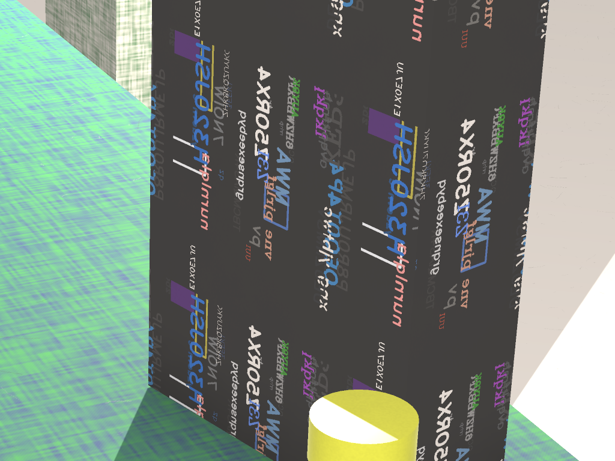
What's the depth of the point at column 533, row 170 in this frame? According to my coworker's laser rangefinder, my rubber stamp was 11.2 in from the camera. 127.6 in
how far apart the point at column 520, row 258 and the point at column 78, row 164 15.4 in
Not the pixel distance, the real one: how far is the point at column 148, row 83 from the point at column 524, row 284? 38.6 in
